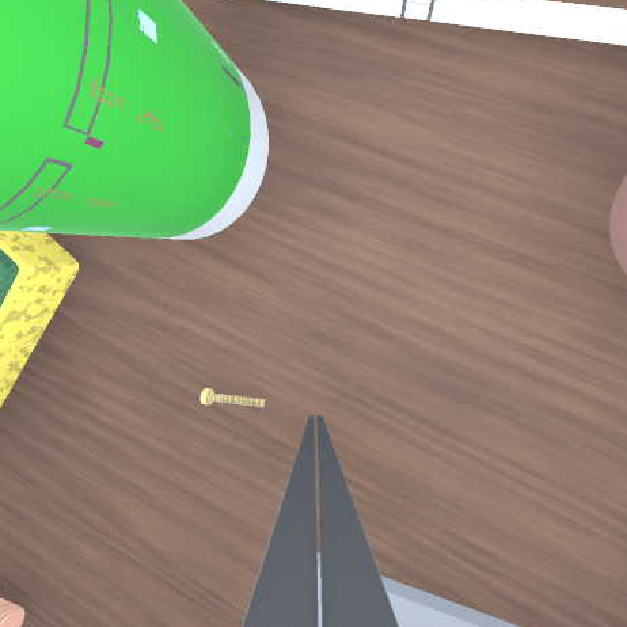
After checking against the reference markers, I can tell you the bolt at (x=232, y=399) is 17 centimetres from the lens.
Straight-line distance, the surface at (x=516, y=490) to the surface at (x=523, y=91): 16 centimetres.
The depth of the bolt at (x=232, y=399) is 17 centimetres.
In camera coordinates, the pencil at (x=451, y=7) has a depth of 12 centimetres.
